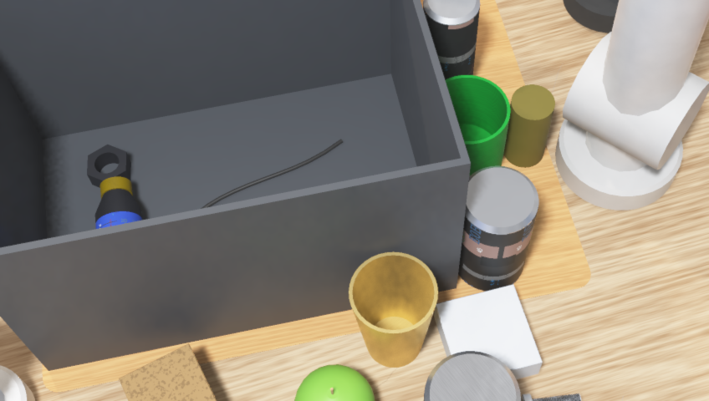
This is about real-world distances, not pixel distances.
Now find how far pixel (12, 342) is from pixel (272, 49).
~369 mm
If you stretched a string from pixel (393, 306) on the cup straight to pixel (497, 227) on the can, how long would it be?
~134 mm
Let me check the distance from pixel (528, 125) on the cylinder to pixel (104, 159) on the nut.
~420 mm
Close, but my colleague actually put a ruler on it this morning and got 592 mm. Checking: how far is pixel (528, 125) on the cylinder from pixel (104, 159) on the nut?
592 mm
